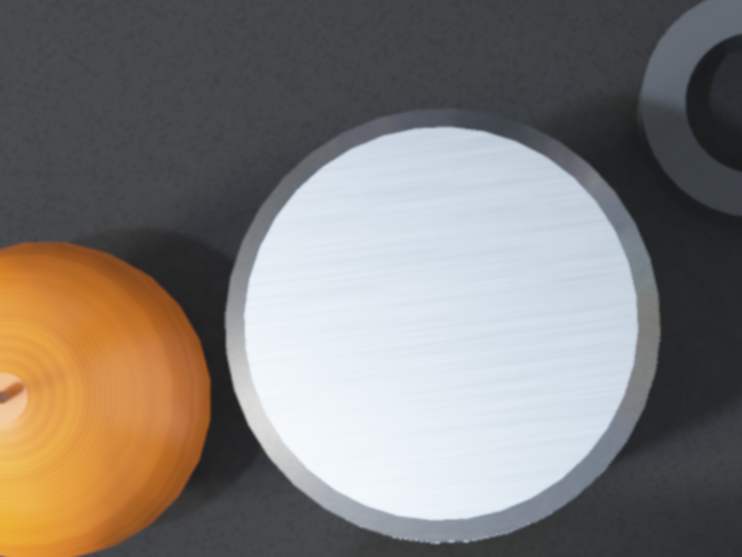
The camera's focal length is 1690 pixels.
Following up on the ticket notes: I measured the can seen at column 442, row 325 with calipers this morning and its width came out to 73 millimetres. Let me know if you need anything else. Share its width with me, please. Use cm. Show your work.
Actual size: about 7.3 cm (your figure)
There's nothing to calculate: the width is 7.3 cm.
